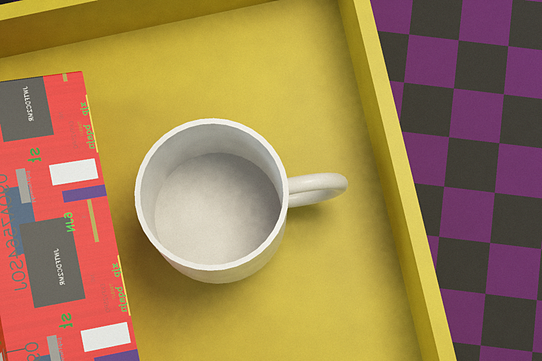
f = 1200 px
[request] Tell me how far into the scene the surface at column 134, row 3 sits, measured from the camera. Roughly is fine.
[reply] Around 29 inches.
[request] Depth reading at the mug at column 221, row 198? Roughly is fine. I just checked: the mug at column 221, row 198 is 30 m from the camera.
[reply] It looks closer to 30 inches, so I'd double-check that 30 m.
